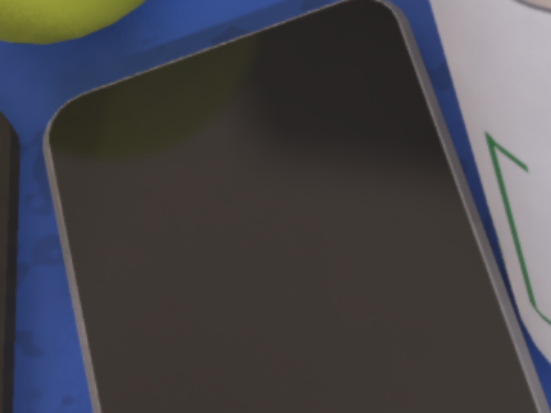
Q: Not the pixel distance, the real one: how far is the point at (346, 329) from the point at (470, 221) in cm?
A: 3
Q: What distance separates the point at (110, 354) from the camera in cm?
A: 29.3
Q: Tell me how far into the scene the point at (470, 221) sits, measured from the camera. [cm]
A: 28.8
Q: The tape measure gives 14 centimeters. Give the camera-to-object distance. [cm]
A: 14
